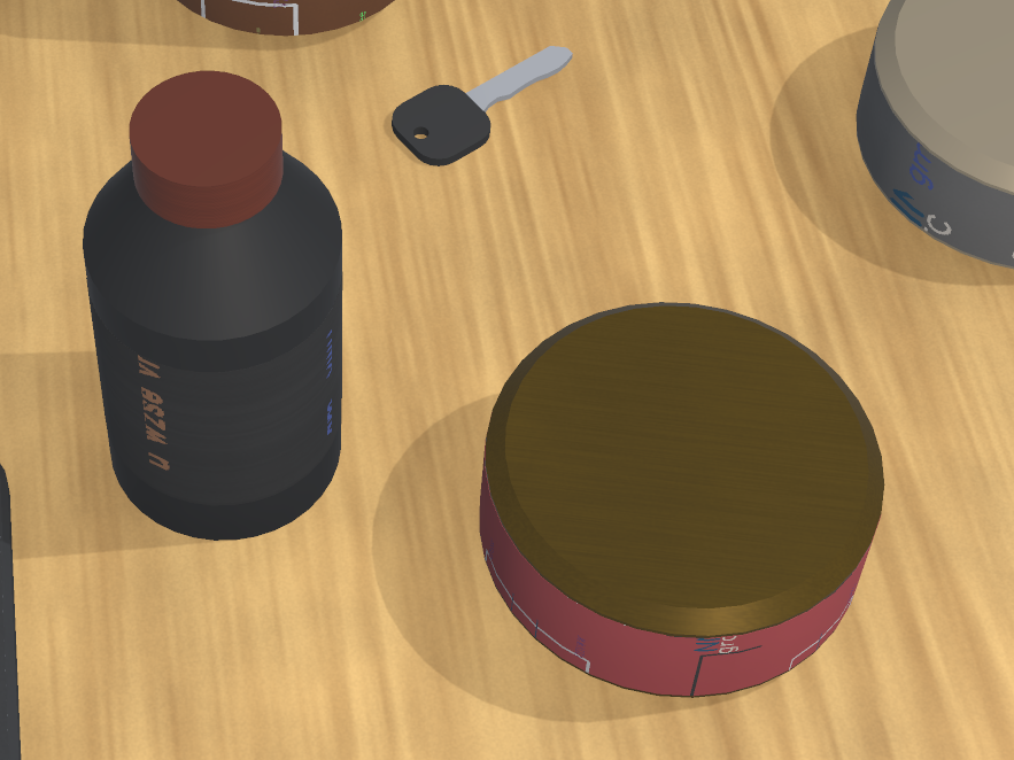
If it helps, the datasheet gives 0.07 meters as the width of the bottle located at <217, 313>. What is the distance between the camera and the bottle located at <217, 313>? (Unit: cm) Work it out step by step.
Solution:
True size = 7.0 cm (from the question)
Endpoints: (90, 305), (341, 305)
Size in pixels = 341 - 90 = 251 px
Focal length ≈ 2400 px
Distance from the camera = focal length × true size / size in pixels = 2400 × 7.0 / 251 = 66.9 cm
